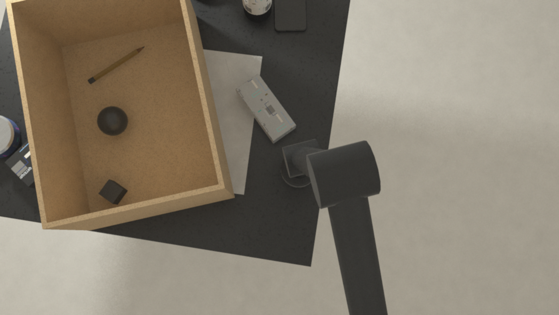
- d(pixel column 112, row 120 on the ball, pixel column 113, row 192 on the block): 5.5 inches
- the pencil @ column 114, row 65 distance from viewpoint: 43.7 inches
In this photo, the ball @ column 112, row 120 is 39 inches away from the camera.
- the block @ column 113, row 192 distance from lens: 39.1 inches
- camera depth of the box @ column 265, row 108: 40.3 inches
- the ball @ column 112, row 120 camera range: 39 inches
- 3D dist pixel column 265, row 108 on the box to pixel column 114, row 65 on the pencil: 12.3 inches
